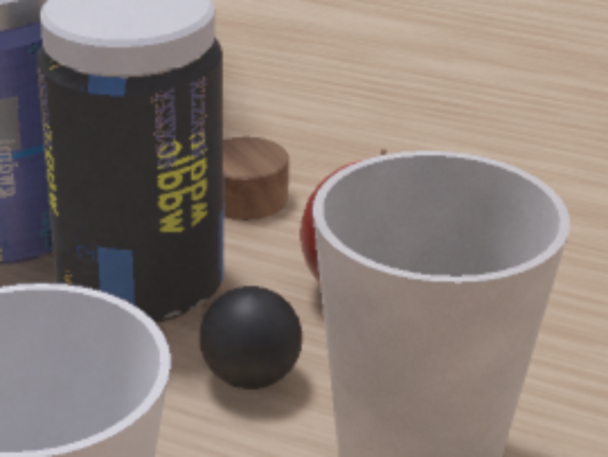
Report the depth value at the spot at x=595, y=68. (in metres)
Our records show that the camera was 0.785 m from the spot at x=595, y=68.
0.785
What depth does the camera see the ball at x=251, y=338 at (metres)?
0.519
